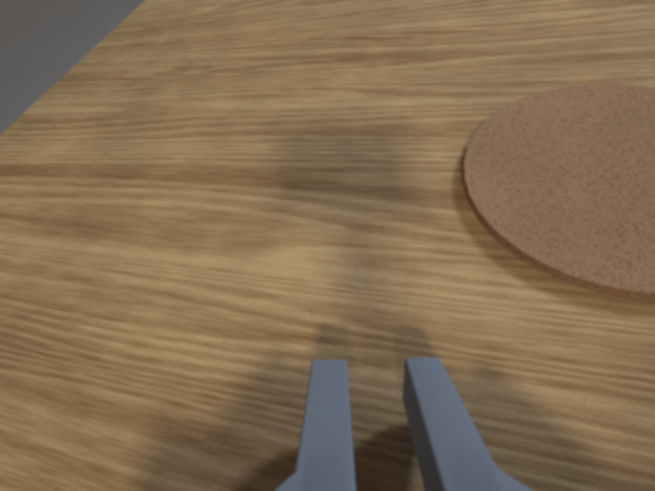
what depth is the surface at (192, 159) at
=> 7.3 inches
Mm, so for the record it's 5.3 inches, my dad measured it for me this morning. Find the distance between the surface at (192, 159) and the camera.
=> 5.3 inches
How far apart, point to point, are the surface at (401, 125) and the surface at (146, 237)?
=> 3.3 inches
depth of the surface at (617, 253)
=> 3.2 inches
